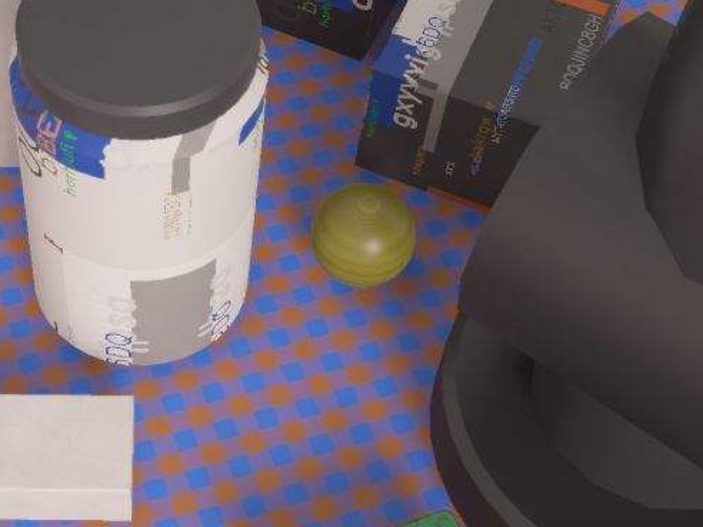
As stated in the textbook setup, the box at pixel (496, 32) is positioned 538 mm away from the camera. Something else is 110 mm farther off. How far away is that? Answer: 648 mm
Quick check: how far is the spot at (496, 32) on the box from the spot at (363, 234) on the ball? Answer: 100 mm
